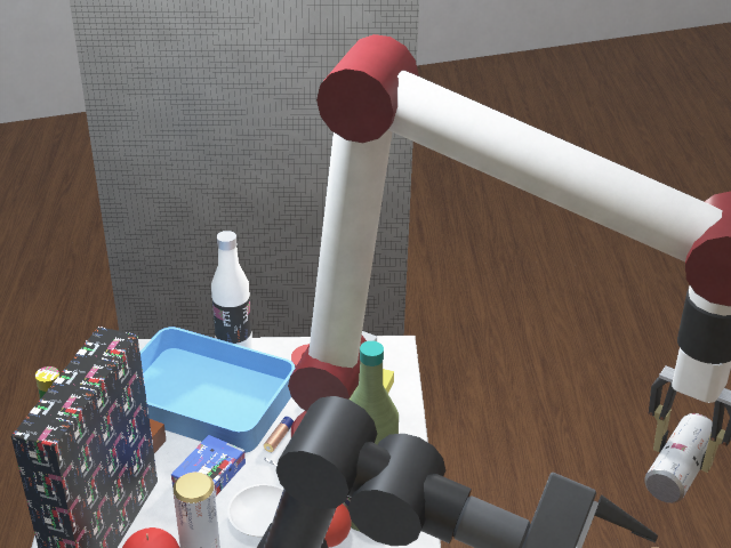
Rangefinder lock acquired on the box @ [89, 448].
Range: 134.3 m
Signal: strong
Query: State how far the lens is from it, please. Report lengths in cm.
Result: 134.3 m can't be right. It looks like about 134.3 centimetres.
